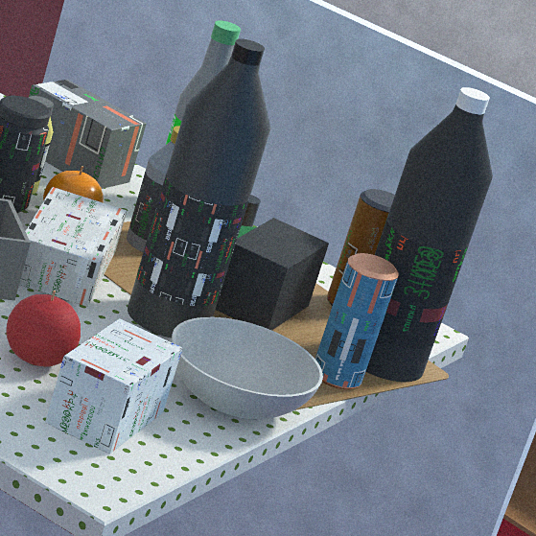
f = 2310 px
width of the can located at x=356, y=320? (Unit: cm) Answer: Measured across, the can located at x=356, y=320 comes to 5 centimetres.
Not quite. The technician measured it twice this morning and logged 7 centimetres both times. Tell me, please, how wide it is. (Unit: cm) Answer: The width of the can located at x=356, y=320 is 7 centimetres.
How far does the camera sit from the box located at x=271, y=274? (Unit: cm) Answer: In camera coordinates, the box located at x=271, y=274 has a depth of 326 centimetres.
